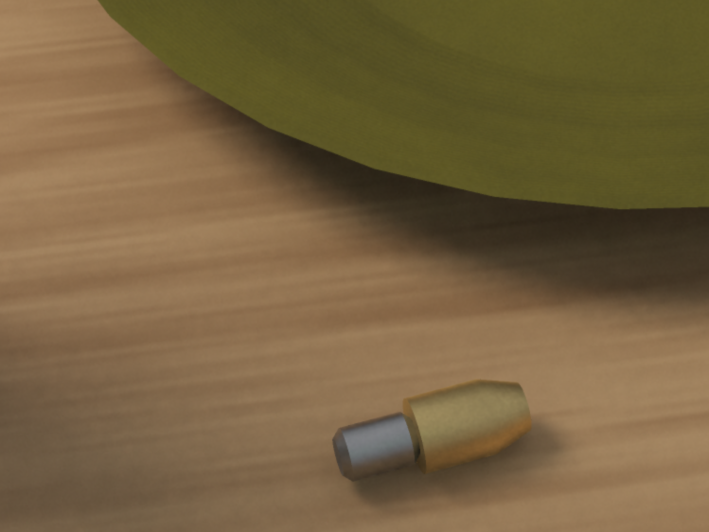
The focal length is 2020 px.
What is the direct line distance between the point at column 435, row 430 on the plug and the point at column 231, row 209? 3.1 in
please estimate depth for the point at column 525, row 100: 16.1 in
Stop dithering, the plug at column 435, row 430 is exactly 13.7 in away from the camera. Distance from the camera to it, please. 13.7 in
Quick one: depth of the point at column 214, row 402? 14.6 in
